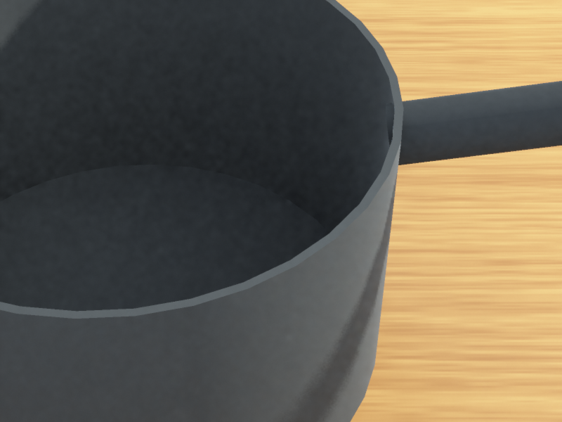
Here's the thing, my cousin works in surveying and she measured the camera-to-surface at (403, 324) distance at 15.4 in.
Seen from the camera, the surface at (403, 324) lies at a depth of 15.4 in.
